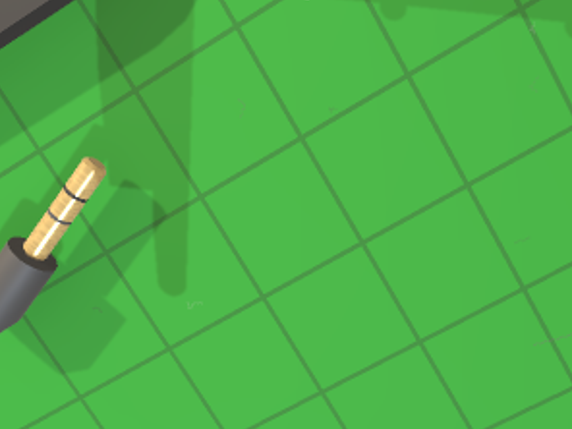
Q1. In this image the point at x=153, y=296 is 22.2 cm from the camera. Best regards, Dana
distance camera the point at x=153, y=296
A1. 22.2 cm

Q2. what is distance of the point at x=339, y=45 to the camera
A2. 20.1 cm

